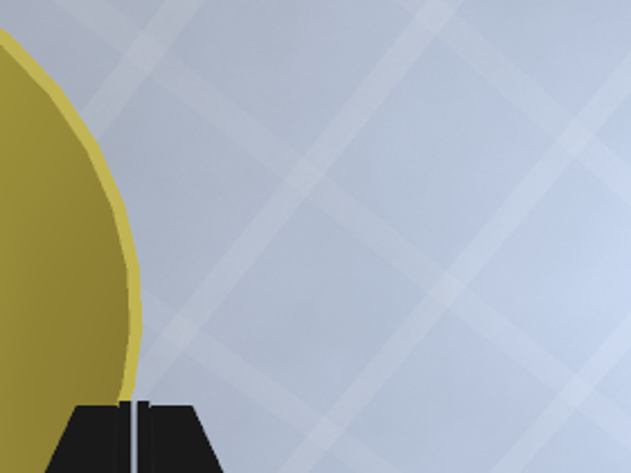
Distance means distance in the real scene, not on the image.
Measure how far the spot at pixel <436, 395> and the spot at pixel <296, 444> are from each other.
Approximately 4.2 centimeters
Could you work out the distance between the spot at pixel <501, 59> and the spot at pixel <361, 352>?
Approximately 8.7 centimeters
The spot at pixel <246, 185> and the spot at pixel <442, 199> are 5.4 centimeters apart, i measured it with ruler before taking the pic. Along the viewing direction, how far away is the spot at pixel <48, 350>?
Approximately 20.1 centimeters
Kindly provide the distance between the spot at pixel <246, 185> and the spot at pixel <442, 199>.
5.4 centimeters
